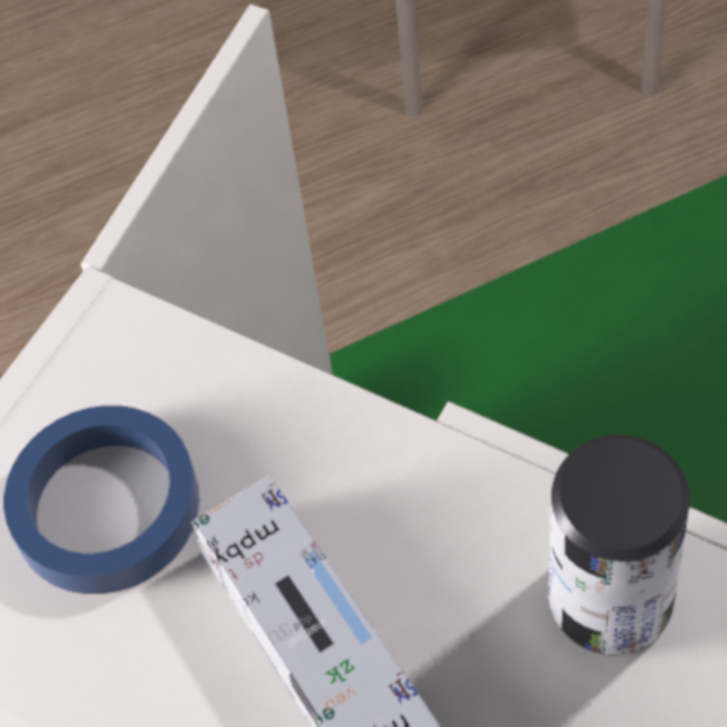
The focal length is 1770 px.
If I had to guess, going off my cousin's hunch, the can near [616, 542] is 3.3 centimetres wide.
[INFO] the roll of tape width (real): 10 centimetres.
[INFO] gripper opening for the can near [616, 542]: 6.3 centimetres.
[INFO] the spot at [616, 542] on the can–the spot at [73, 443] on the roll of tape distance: 33 centimetres.
